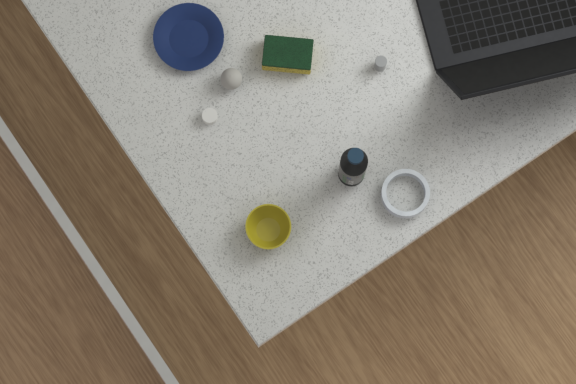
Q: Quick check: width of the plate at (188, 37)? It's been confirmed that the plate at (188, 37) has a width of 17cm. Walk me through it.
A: Real span = 17.0 cm, as given
There's nothing to calculate: the width is 17.0 cm.
